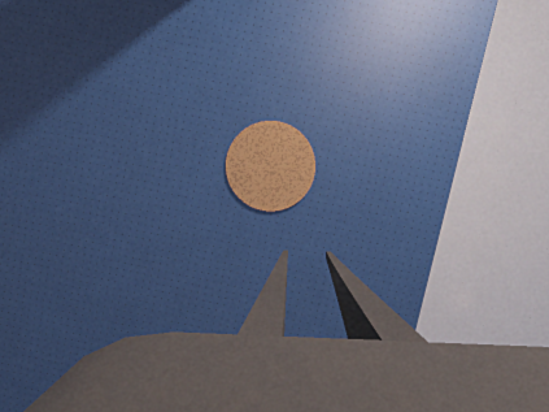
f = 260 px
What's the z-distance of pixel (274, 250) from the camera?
About 301 millimeters.
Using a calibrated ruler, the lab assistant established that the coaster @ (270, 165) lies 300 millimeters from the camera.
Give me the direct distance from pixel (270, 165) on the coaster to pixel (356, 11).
It comes to 200 millimeters.
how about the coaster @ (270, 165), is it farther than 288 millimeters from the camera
yep
